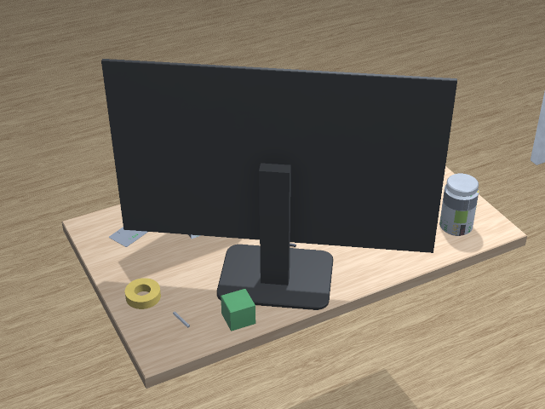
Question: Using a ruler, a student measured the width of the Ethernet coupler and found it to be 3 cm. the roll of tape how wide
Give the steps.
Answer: Distance ≈ 172.2 cm
Edge pixels: (125, 293), (160, 293)
Size in pixels = 160 − 125 = 35 px
Focal length ≈ 890 px
Real size = distance × size in pixels ÷ focal length = 172.2 × 35 ÷ 890 = 6.8 cm
